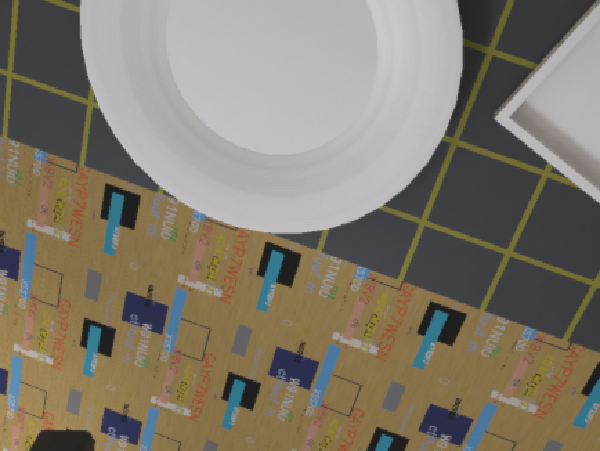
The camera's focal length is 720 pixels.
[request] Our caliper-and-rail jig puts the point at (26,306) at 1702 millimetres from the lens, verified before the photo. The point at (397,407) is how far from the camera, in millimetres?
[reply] 1574
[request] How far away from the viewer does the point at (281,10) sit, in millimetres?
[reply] 399
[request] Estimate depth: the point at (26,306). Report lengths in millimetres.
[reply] 1702
